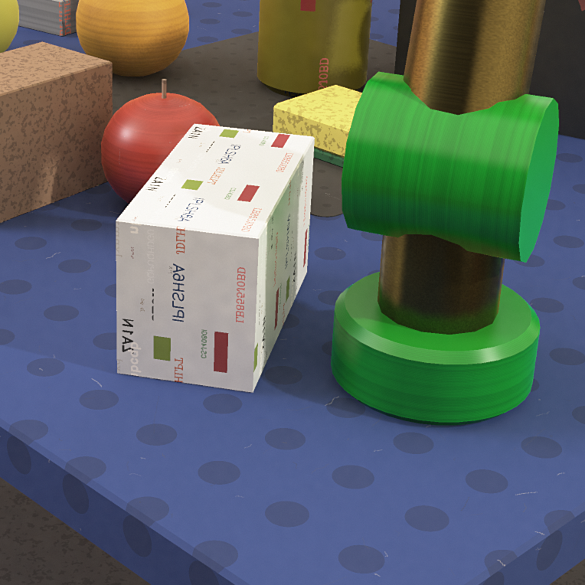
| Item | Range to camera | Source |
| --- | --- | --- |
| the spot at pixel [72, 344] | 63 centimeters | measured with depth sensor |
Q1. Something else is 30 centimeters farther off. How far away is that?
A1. 93 centimeters

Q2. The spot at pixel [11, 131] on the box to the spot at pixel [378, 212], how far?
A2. Approx. 25.5 centimeters

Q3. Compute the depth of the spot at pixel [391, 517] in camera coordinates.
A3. Approx. 52.2 centimeters

